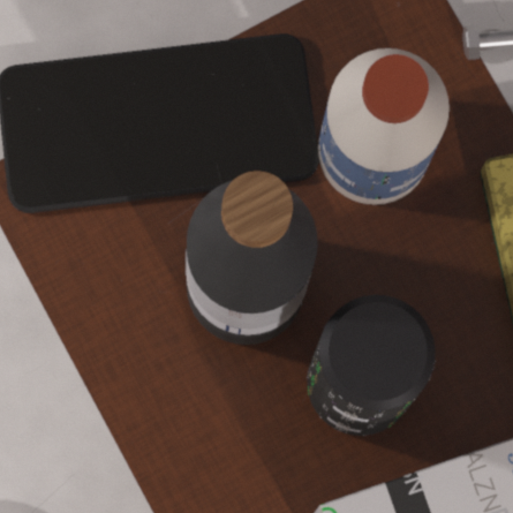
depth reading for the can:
47.2 in
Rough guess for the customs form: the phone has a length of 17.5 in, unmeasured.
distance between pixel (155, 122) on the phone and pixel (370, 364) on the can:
8.4 in
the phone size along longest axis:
6.3 in
